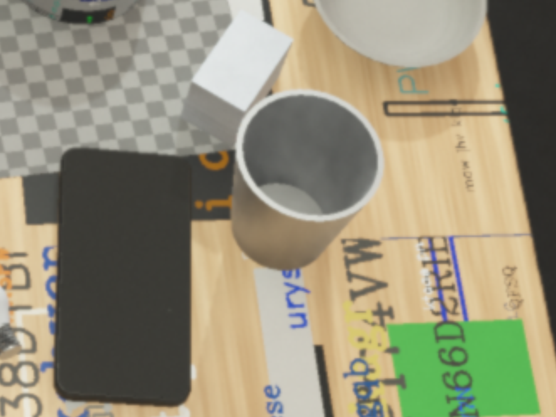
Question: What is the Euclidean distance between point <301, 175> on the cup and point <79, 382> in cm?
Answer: Around 17 cm.

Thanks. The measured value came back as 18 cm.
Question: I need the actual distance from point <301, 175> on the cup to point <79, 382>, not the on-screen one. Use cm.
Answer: 18 cm.

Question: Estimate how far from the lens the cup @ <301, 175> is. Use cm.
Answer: Around 133 cm.

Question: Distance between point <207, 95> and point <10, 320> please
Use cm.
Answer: Around 17 cm.

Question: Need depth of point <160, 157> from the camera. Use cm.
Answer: Around 132 cm.

